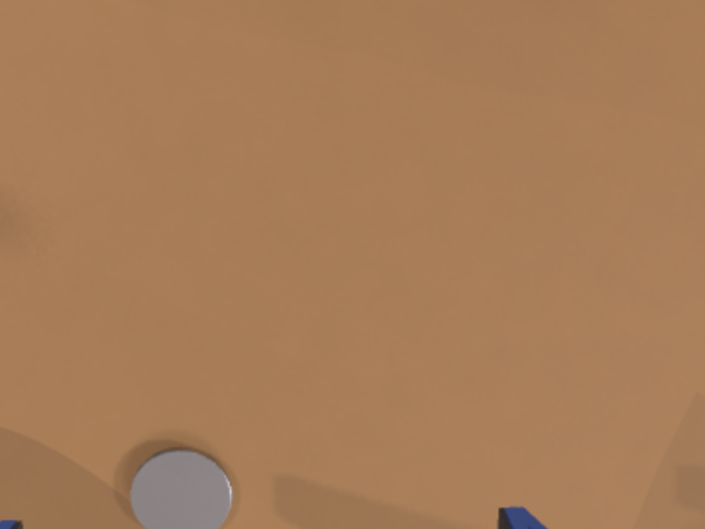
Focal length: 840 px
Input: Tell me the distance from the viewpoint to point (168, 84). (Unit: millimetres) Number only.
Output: 157
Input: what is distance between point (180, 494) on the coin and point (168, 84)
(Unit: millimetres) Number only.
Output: 84
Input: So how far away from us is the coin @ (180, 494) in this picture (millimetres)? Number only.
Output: 178
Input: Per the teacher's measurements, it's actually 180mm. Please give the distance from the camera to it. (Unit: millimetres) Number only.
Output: 180
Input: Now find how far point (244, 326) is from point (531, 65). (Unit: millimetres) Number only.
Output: 77
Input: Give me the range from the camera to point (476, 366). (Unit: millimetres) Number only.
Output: 177
